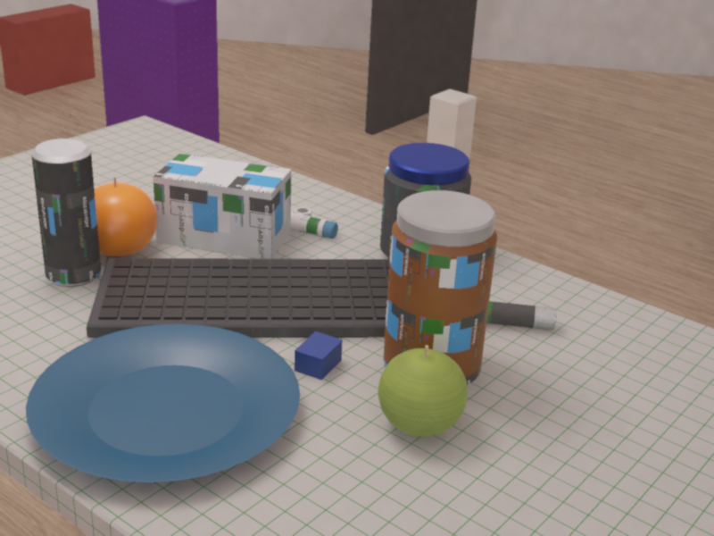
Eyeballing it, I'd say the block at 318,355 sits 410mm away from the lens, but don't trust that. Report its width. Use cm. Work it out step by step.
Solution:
Depth ~ 85.0 cm
Opposite edges: (297, 348), (339, 362)
Size in the image = sqrt((339 - 297)**2 + (362 - 348)**2) = 44 px
Focal length ~ 1000 px
Actual size = depth * size in the image / focal length = 85.0 * 44 / 1000 = 3.7 cm
